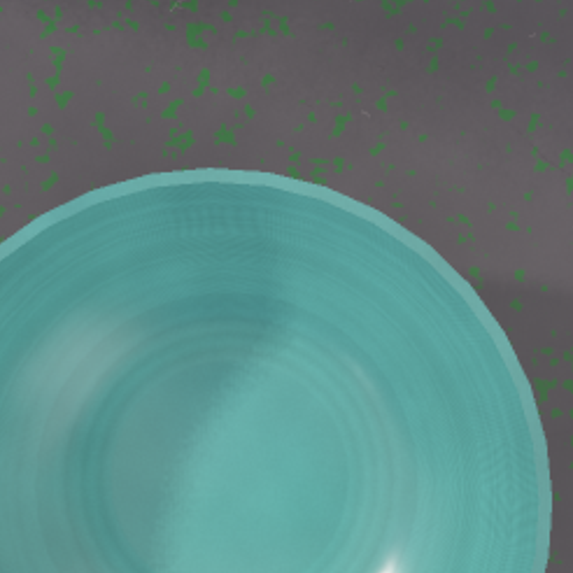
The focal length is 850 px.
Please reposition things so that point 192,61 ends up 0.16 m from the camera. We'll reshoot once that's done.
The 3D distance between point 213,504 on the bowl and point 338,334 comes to 0.056 m.
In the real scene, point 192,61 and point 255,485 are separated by 0.115 m, point to point.
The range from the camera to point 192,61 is 0.235 m.
